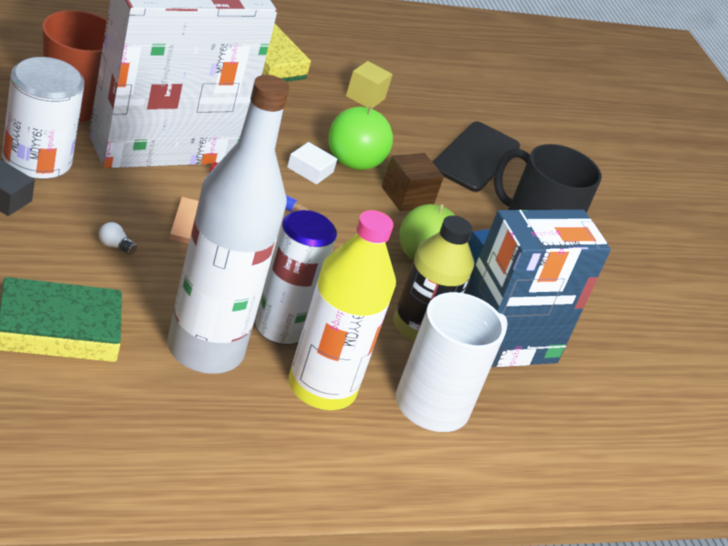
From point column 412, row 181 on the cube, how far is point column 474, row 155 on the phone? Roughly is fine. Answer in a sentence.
The distance is about 7 in.
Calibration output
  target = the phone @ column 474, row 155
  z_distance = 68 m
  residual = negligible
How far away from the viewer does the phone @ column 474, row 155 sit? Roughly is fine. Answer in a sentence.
Roughly 68 in. The 68 m figure must have the wrong number or unit.
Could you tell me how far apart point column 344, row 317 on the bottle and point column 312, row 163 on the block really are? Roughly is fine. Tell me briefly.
approx 15 in
